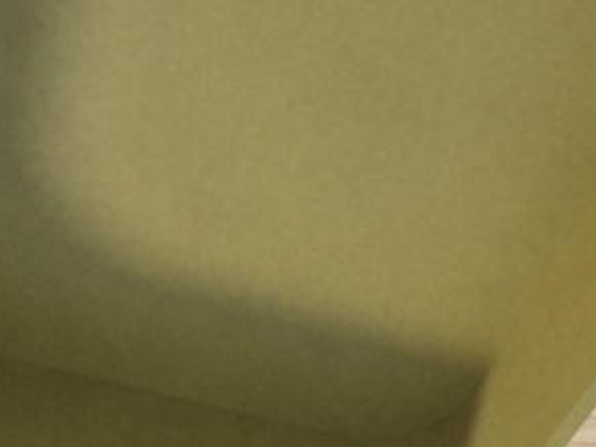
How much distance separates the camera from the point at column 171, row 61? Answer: ~25.2 cm
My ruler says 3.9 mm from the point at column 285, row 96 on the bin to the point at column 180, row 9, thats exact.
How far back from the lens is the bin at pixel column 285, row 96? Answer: ~25.5 cm
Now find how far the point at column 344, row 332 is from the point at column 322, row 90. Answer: ~10.2 cm
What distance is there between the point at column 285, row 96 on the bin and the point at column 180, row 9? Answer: That 3.9 mm doesn't fit this picture. I'd estimate 3.9 cm.
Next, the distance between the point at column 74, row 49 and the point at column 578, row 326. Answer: ~17.4 cm
